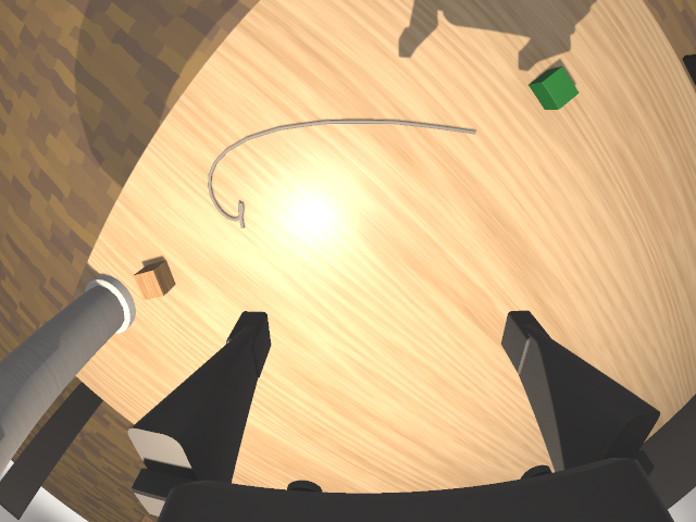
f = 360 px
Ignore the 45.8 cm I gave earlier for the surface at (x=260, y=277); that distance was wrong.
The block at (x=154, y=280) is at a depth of 40 cm.
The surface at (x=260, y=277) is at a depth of 43.3 cm.
